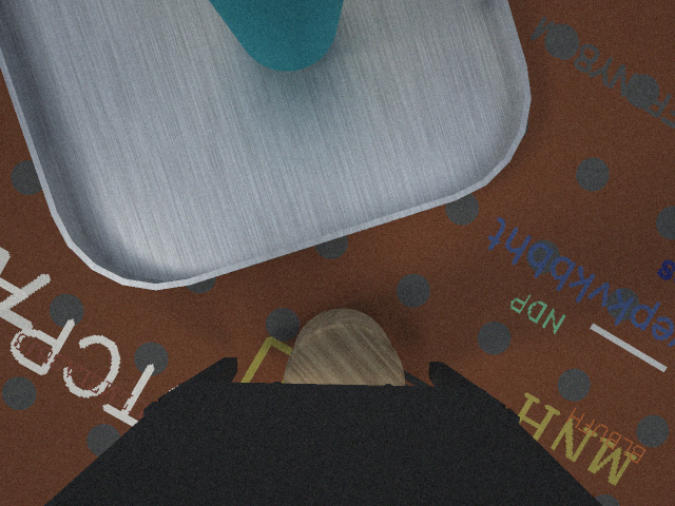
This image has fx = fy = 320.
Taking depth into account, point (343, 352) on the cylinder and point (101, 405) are 129 mm apart.
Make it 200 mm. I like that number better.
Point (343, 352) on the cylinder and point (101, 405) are 129 mm apart.
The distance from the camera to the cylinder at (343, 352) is 126 mm.
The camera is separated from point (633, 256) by 159 mm.
